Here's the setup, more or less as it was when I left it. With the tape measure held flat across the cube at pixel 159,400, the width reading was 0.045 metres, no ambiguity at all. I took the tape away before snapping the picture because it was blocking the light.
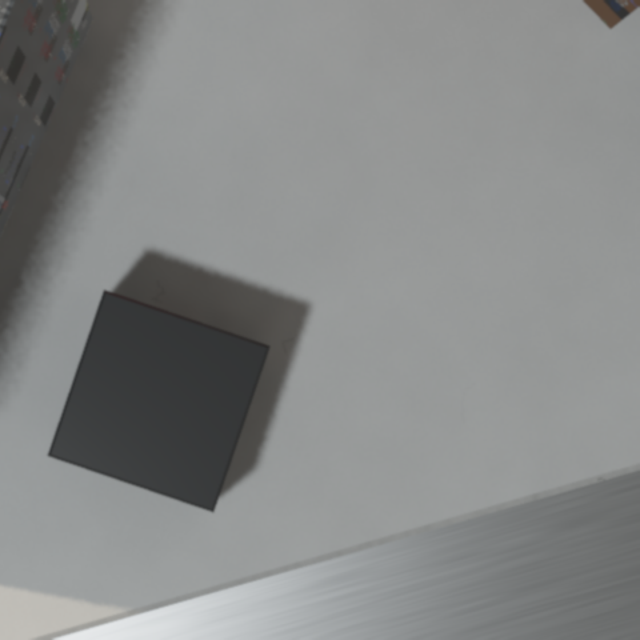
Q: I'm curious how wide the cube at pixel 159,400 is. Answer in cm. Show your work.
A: Actual size = 4.5 cm, as given
No estimate is needed, so the answer is 4.5 cm.
